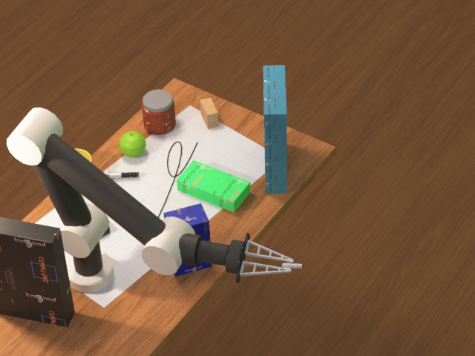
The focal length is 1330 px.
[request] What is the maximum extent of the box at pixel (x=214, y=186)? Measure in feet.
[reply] I make the box at pixel (x=214, y=186) about 0.6 ft.
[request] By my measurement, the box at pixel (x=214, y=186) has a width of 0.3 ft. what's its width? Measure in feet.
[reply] Using the given value, 0.3 ft.
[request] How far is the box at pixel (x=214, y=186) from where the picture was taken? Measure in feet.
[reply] That's 11.4 ft.
